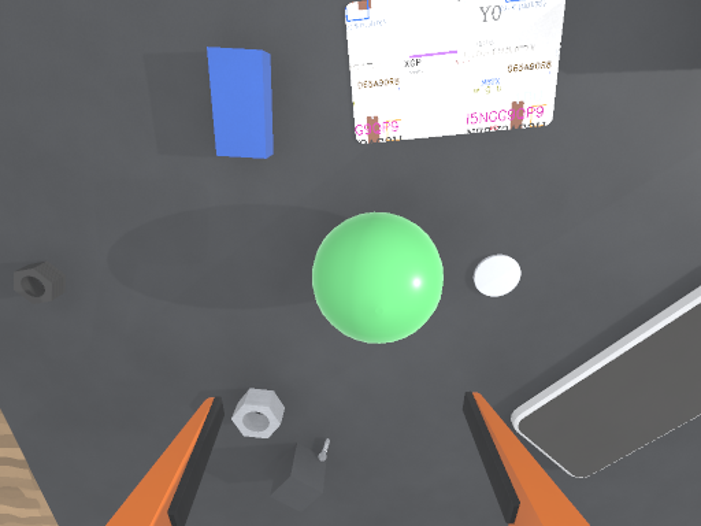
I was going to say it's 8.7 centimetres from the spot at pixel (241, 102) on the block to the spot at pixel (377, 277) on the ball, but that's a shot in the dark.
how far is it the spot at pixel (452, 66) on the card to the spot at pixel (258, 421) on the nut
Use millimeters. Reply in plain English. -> A straight line from the spot at pixel (452, 66) on the card to the spot at pixel (258, 421) on the nut would be 221 mm long.
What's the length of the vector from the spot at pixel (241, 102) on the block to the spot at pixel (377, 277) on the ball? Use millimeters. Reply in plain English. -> Between the spot at pixel (241, 102) on the block and the spot at pixel (377, 277) on the ball, the distance is 90 mm.
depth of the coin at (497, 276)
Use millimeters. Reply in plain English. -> The camera sees the coin at (497, 276) at a depth of 193 mm.
